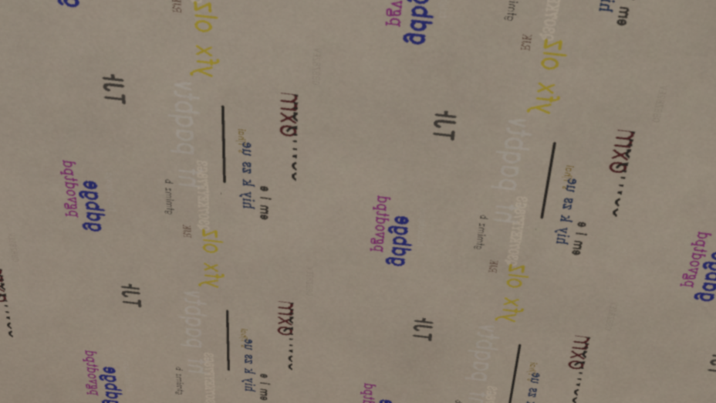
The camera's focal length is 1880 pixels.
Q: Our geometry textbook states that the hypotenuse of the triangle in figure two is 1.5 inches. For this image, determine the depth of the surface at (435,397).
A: 14.9 inches, roughly.
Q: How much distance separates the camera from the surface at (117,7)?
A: Approximately 12.1 inches.
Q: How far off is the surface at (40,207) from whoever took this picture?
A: 13.7 inches from the camera.
